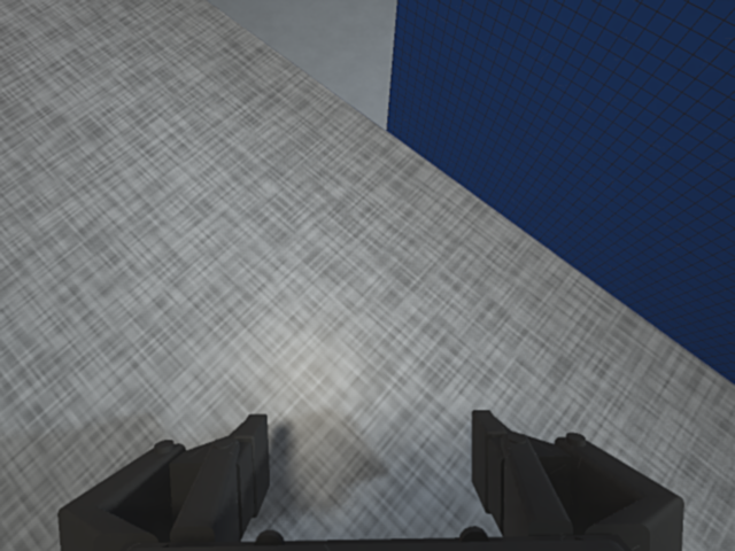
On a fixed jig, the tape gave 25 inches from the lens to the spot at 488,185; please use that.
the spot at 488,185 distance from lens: 25 inches.
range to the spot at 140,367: 6 inches.
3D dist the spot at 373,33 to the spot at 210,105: 47 inches.
